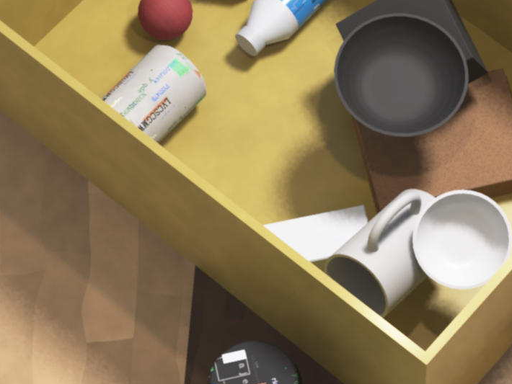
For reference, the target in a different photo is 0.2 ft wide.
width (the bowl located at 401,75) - 0.4 ft
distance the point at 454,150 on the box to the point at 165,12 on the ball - 1.1 ft
